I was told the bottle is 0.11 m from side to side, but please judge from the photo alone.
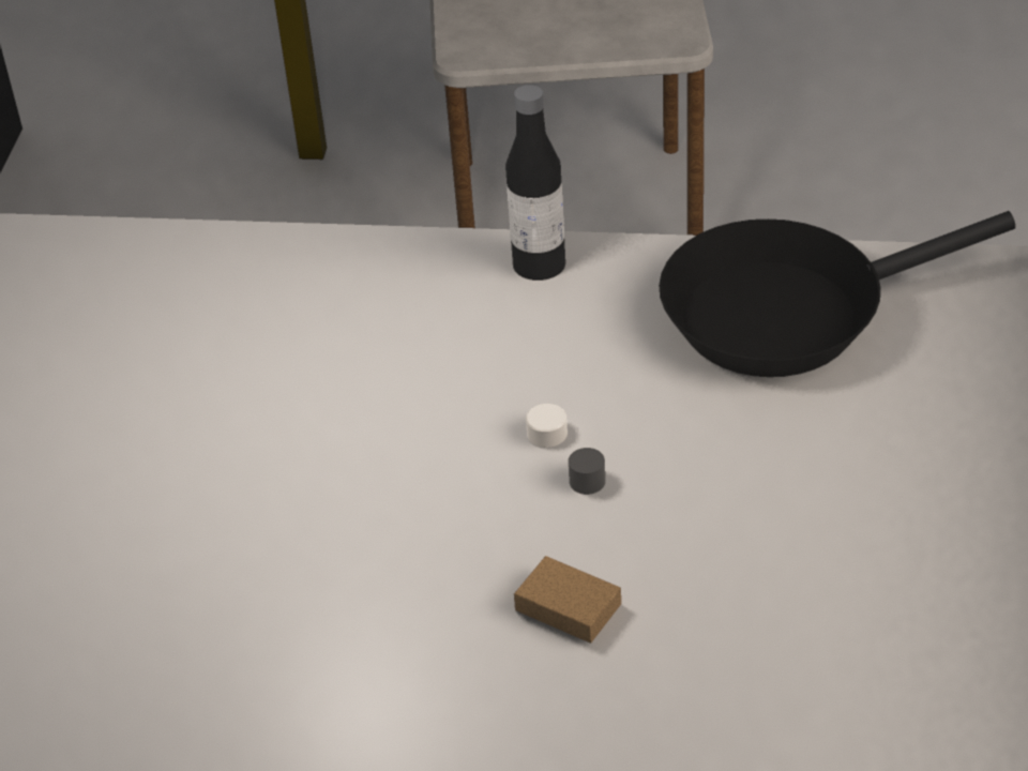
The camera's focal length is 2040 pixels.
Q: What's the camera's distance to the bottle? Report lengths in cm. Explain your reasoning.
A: Physical size ≈ 5.9 cm
Endpoints: (506, 184), (561, 181)
Size in pixels = √((561 - 506)² + (184 - 181)²) = 55 px
Depth = focal length · physical size / size in pixels = 2040 · 5.9 / 55 = 218.8 cm
